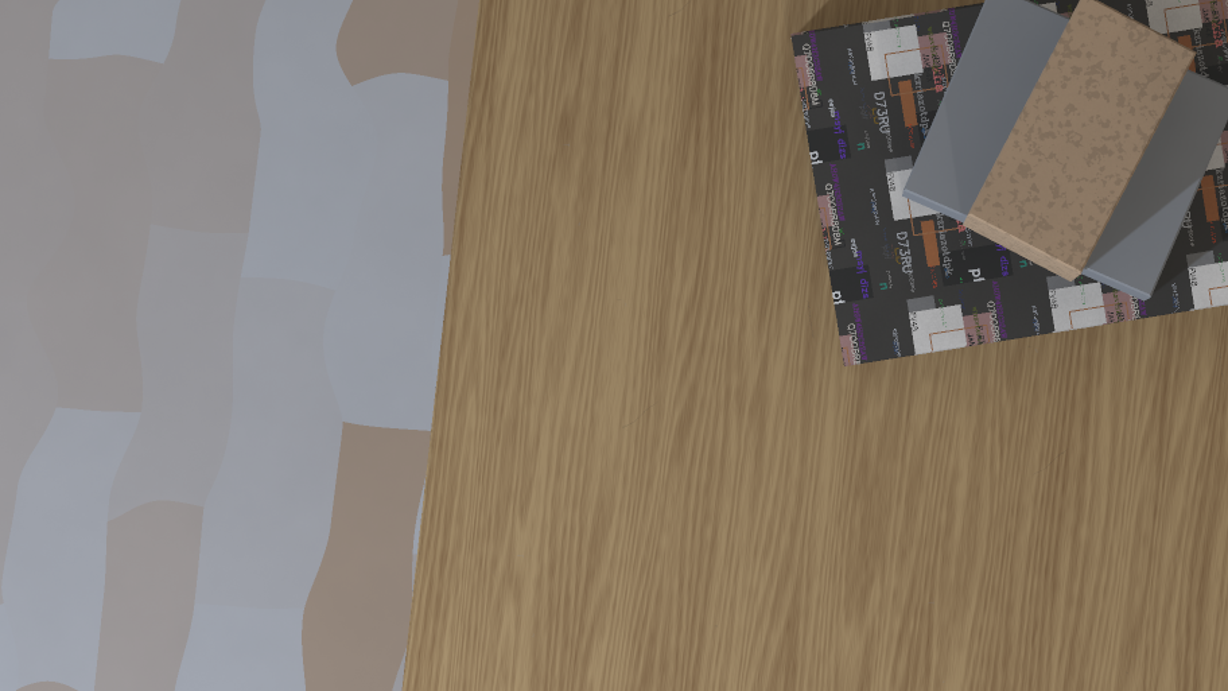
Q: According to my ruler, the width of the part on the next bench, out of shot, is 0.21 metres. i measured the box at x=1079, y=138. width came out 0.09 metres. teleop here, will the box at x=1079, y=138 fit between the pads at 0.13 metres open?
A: yep
